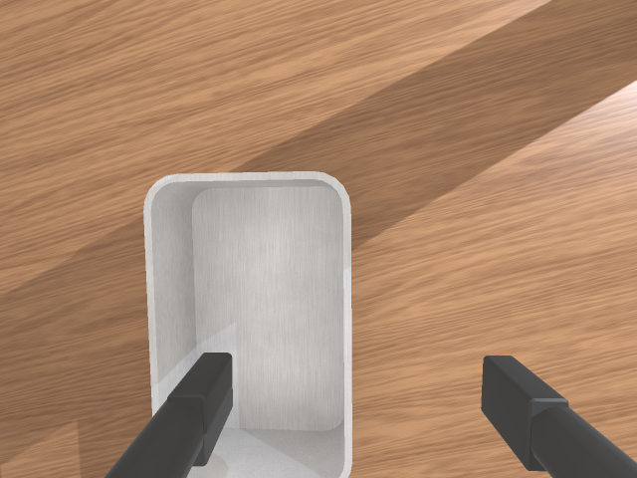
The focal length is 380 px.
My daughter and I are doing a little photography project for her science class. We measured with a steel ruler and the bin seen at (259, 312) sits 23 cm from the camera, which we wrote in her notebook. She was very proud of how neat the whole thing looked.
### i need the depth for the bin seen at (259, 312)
23 cm.

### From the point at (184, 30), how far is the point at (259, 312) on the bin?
17 cm.

